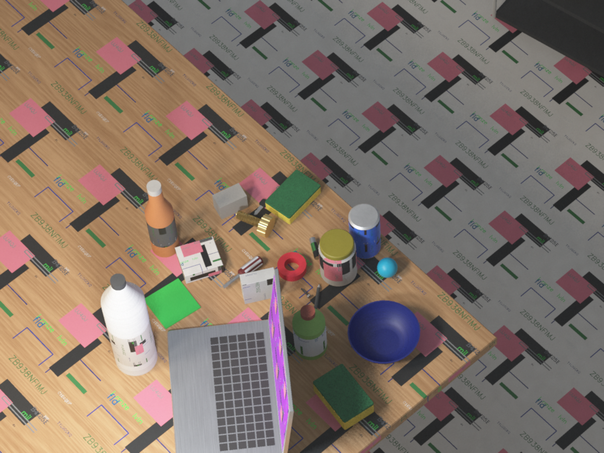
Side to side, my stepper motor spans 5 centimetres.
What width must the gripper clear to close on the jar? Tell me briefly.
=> 8 centimetres or so.
